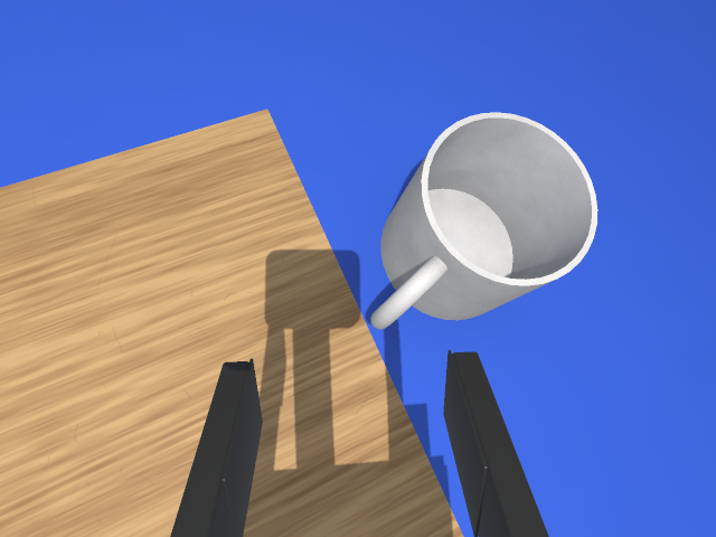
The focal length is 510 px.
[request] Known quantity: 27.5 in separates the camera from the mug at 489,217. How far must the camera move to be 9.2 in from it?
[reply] 18.3 in.
